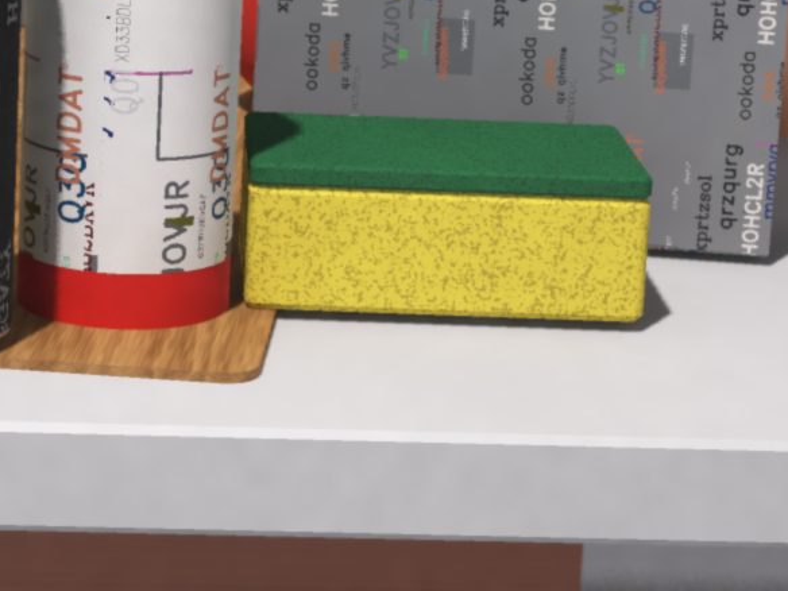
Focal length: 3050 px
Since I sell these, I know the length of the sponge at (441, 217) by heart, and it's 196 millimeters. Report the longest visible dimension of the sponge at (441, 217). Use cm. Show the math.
Actual span ≈ 19.6 cm (as stated)
No estimate is needed, so the answer is 19.6 cm.
